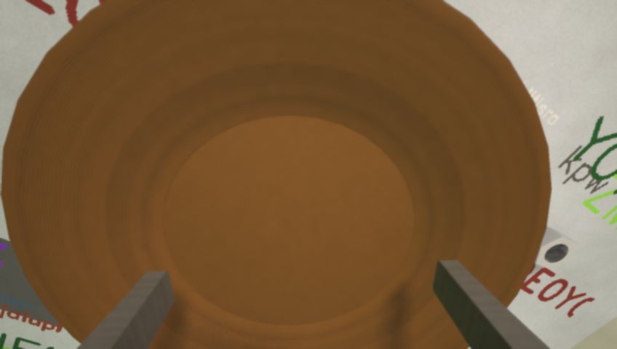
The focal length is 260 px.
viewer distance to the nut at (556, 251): 4.7 inches
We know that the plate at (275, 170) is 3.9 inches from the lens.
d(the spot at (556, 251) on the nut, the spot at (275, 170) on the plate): 5.3 inches
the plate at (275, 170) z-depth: 3.9 inches
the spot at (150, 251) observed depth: 4.2 inches
